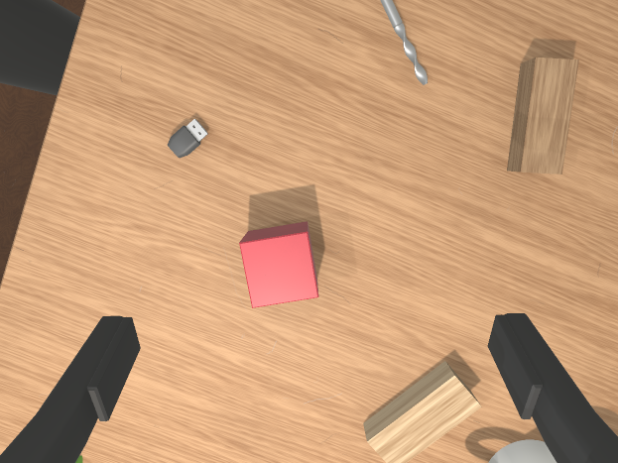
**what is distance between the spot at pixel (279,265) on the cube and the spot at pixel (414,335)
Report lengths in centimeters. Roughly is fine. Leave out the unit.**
14

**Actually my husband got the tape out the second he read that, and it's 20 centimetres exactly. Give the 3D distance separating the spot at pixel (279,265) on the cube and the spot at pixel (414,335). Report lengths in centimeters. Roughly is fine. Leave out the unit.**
20

